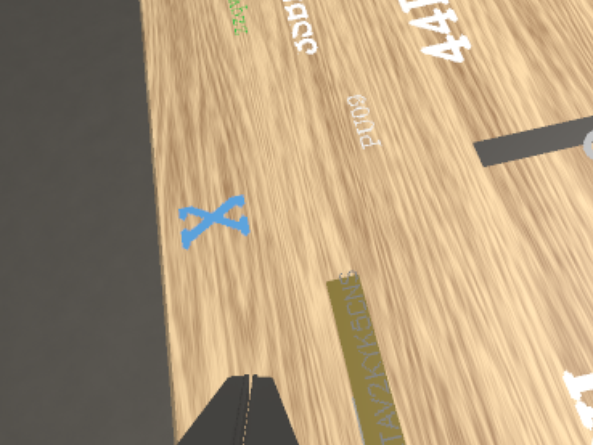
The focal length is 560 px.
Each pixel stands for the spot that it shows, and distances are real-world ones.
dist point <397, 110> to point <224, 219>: 10.1cm
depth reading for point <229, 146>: 27.5cm
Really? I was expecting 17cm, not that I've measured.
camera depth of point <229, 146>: 27.5cm
